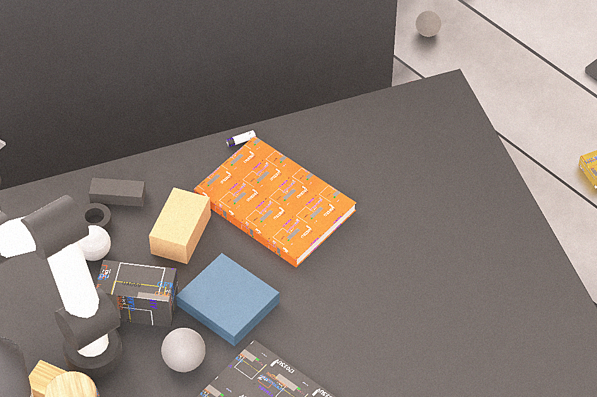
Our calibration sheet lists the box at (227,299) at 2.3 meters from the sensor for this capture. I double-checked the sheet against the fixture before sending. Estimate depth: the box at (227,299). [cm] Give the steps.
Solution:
Distance from the camera = 230.0 cm (from the question)
Answer: 230.0 cm
